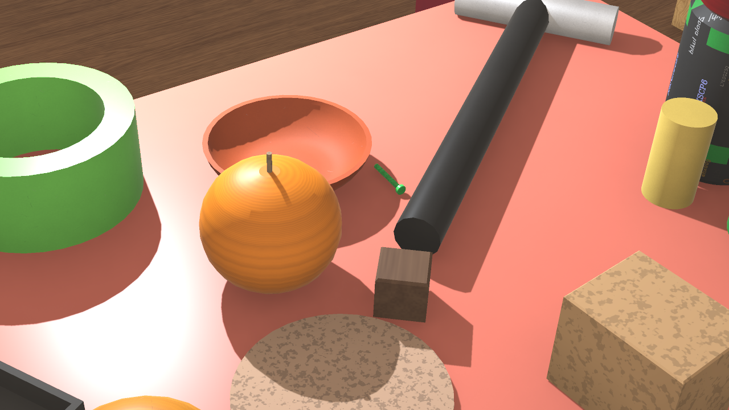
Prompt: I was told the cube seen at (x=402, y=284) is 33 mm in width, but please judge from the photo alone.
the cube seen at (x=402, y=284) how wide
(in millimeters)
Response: It measures about 25 mm.

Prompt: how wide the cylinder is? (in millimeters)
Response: 29 mm wide.

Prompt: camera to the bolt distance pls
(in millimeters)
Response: 572 mm.

